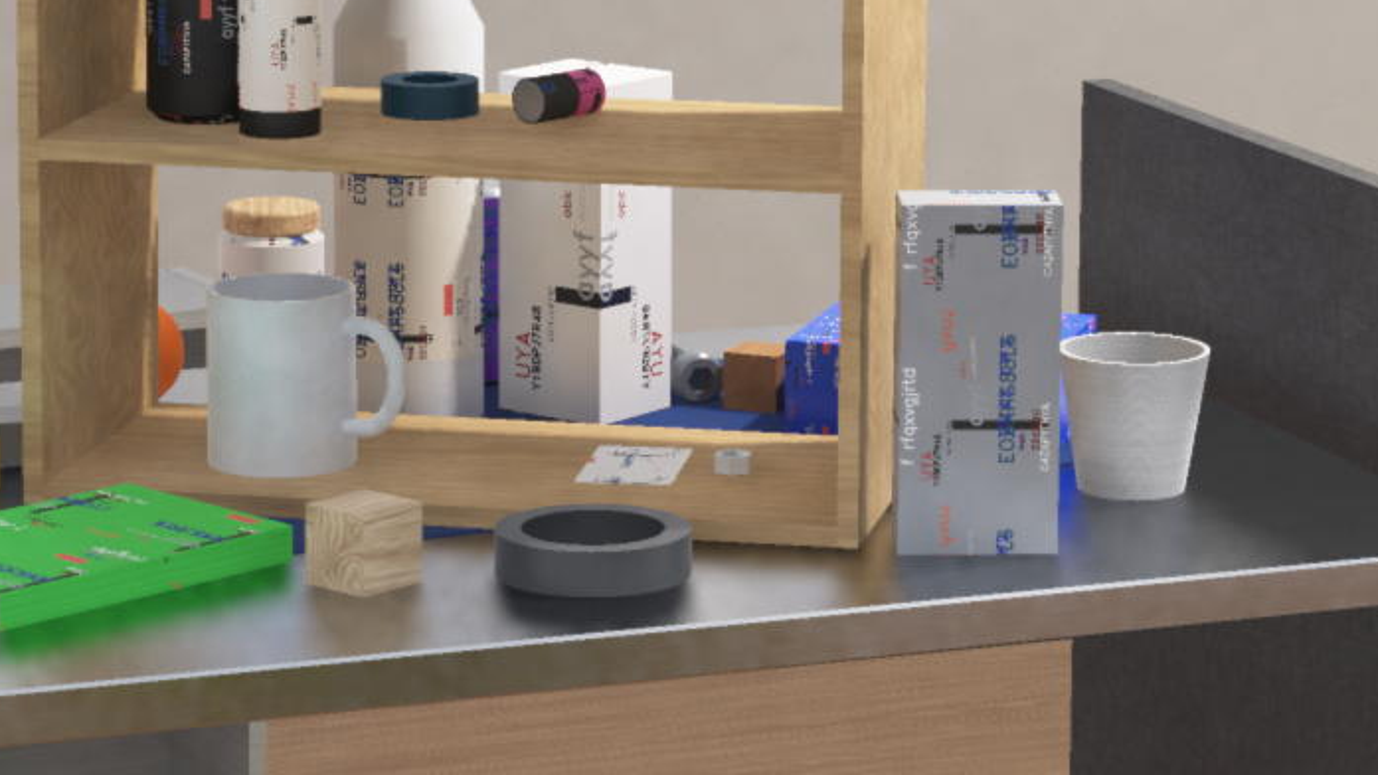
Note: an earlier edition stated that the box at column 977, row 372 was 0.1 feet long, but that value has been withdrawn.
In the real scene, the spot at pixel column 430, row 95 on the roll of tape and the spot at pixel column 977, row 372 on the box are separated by 1.2 feet, point to point.
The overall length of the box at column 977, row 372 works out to 0.6 feet.
